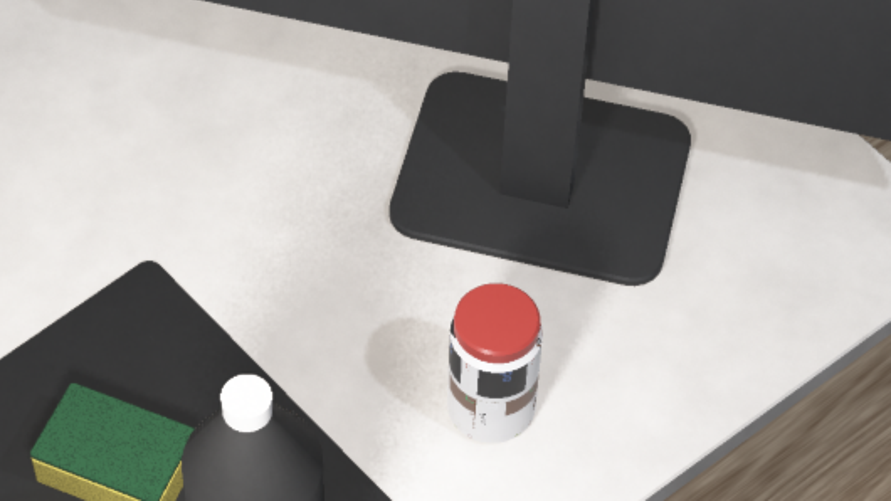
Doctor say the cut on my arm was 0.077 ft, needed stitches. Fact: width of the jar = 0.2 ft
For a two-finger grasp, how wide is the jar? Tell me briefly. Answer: 0.2 ft wide.
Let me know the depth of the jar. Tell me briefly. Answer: That's 5 ft.
